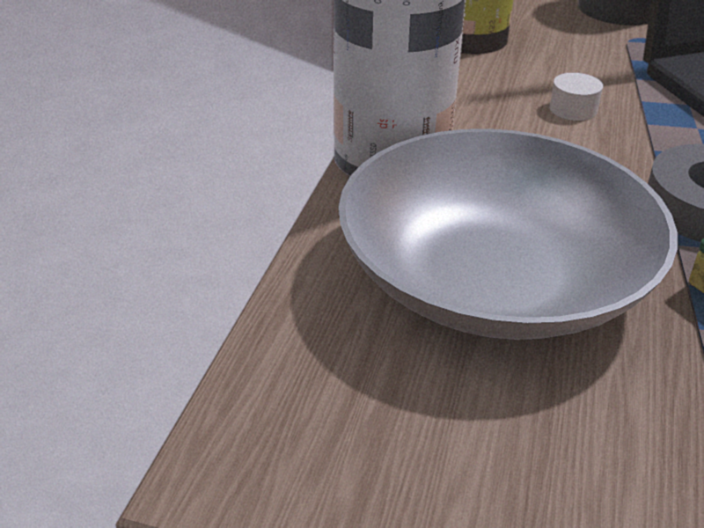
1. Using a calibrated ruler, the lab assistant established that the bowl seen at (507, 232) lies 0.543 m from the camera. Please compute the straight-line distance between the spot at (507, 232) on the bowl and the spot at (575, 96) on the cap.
0.176 m
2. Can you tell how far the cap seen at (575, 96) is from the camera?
0.658 m.
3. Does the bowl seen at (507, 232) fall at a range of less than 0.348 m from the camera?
no
